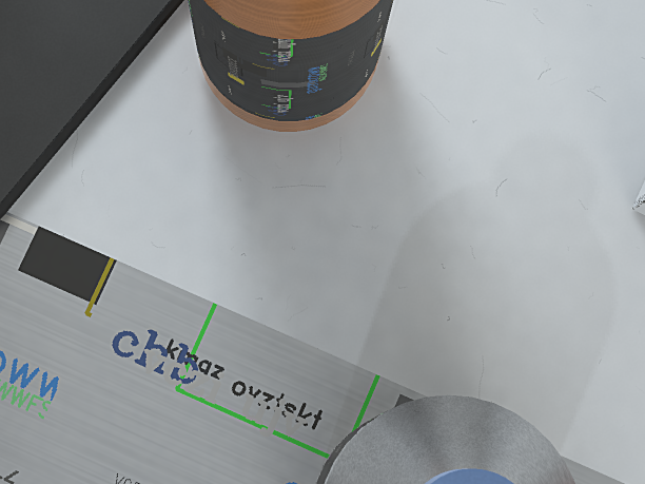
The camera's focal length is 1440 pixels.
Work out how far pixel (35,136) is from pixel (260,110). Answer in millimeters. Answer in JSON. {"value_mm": 76}
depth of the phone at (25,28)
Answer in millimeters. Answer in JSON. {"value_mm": 476}
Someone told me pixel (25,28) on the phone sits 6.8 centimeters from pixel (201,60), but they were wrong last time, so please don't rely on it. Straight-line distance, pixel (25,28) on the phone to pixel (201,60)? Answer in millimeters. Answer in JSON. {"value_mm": 63}
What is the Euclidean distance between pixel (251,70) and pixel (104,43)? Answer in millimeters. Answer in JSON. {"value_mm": 82}
